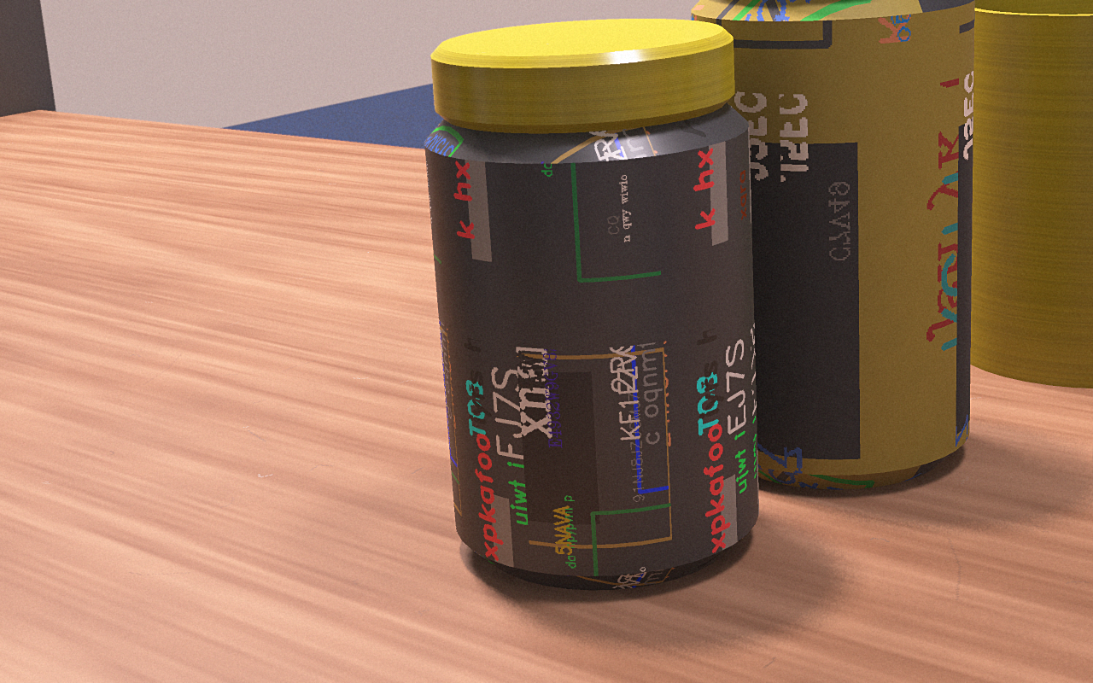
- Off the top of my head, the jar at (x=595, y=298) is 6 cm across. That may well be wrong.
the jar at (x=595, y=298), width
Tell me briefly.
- Maybe 7 cm.
